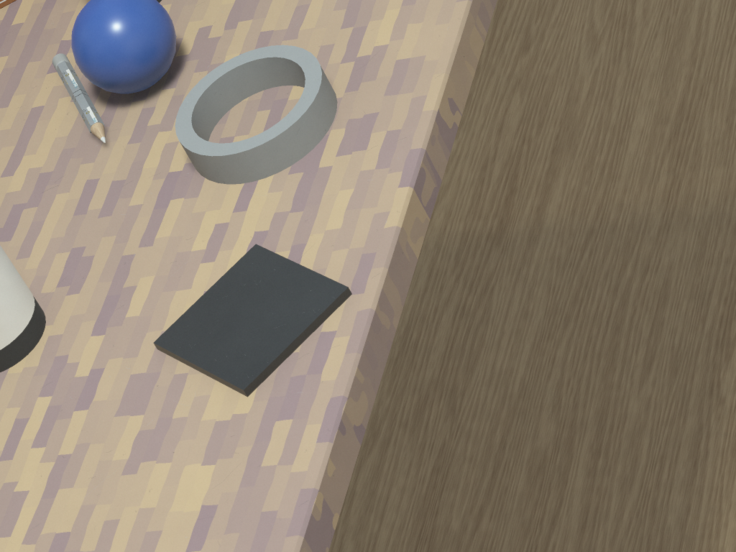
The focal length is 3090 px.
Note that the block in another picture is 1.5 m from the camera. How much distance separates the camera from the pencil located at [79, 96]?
Around 1.98 m.
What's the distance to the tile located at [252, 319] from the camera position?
Around 1.76 m.
